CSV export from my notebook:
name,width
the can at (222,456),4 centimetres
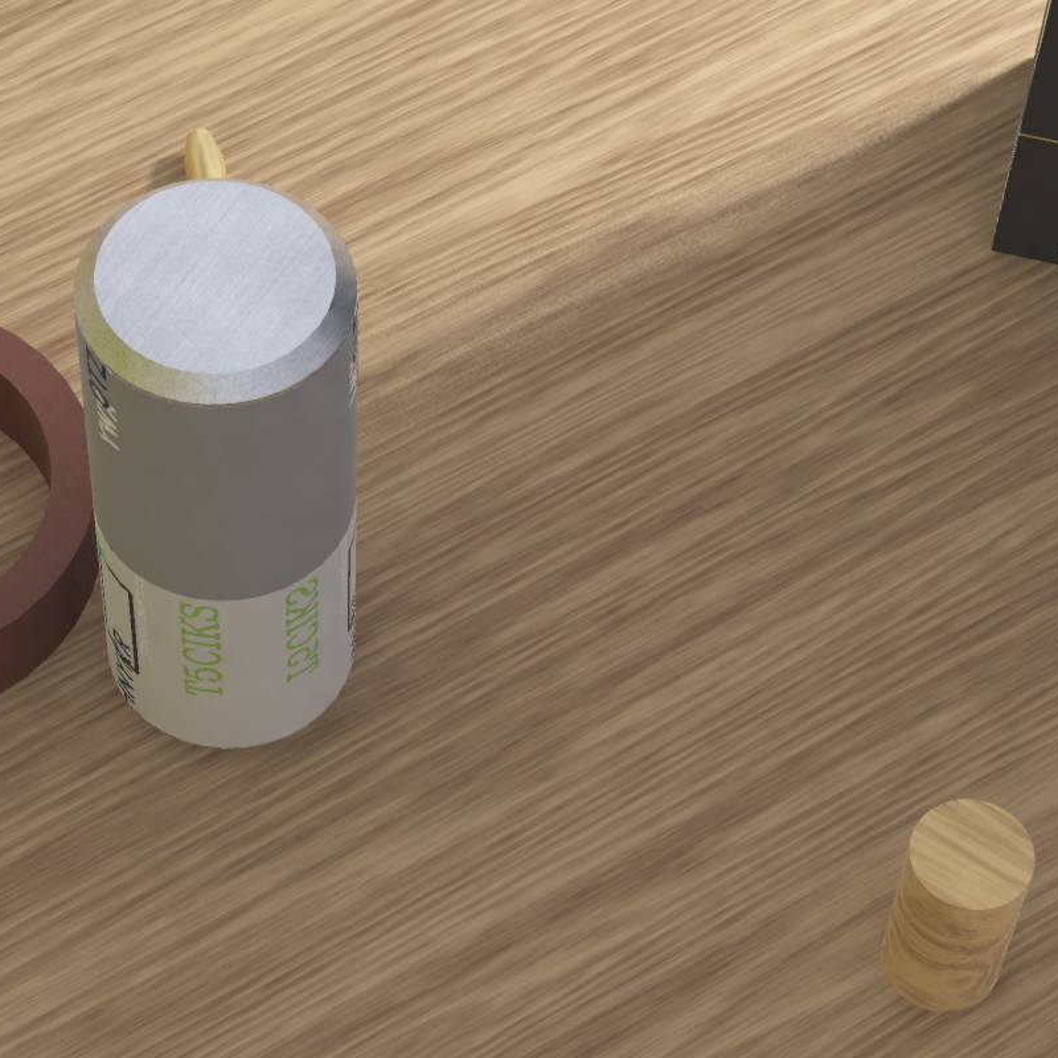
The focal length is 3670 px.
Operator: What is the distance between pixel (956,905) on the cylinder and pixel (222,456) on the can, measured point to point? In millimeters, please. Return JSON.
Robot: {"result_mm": 129}
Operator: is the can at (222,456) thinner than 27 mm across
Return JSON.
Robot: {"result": false}
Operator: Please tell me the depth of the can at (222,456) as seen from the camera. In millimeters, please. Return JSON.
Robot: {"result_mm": 528}
